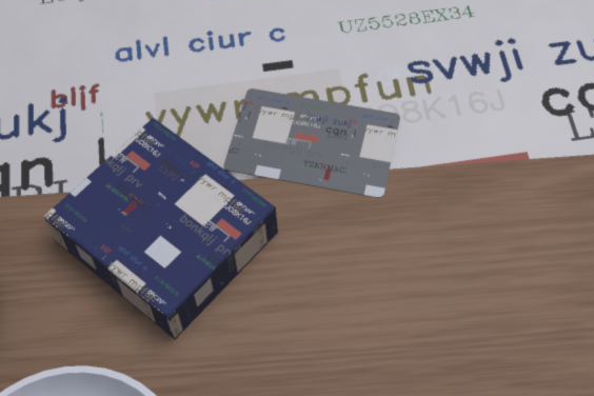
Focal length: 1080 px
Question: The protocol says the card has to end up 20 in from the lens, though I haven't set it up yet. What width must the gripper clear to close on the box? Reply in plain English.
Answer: About 3.4 in.

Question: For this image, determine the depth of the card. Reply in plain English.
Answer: The camera is 22.6 in from the card.

